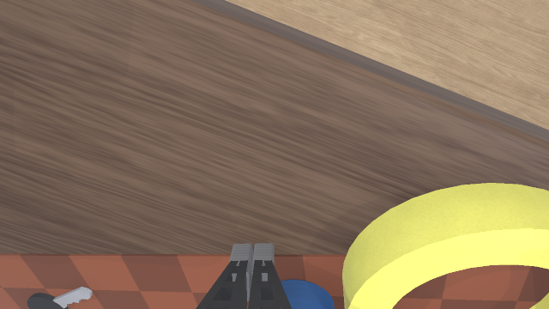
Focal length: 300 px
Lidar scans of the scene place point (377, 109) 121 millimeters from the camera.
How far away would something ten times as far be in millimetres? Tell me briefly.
Going by the figure you gave, it's 1210 millimeters.
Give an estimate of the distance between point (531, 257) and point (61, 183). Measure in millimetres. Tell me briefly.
217 millimeters
